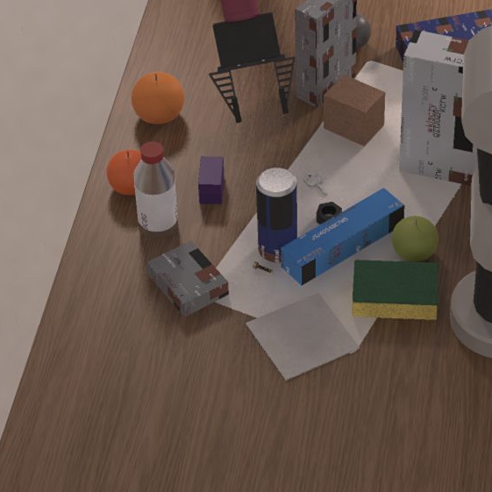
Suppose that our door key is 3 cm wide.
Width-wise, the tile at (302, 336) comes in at 11 cm.
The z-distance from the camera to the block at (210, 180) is 254 cm.
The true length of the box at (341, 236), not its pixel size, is 19 cm.
